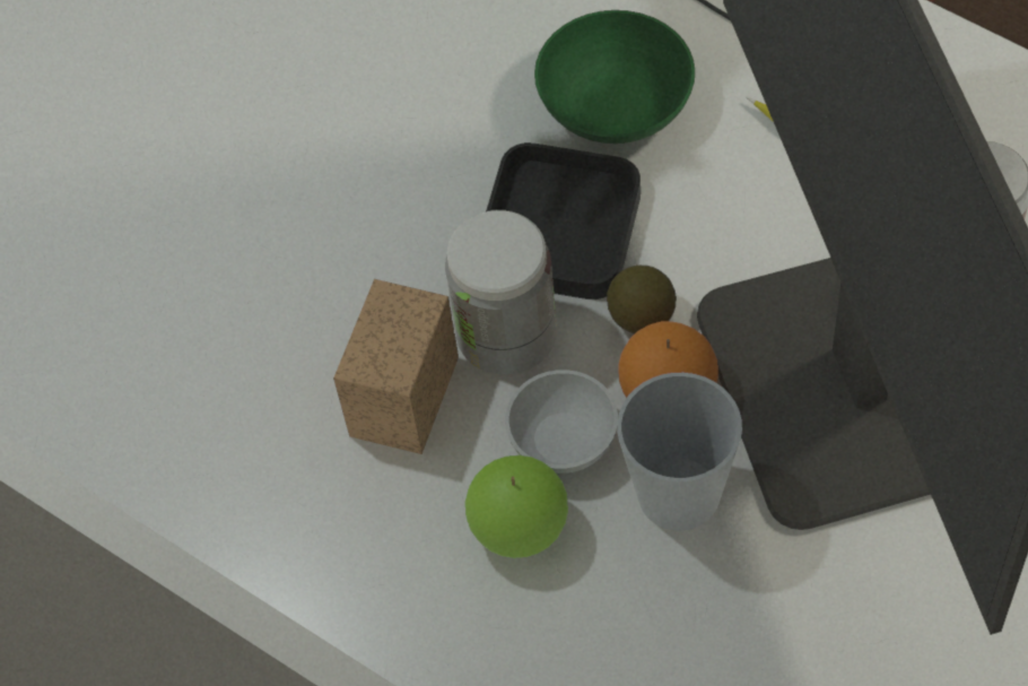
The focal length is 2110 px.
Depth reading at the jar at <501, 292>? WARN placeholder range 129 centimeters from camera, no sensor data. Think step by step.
True span ≈ 7.6 cm
Edge pixels: (450, 297), (552, 287)
Span in pixels = sqrt((552 - 450)^2 + (297 - 287)^2) = 102 px
Depth = focal length * true span / span in pixels = 2110 * 7.6 / 102 = 157.2 cm
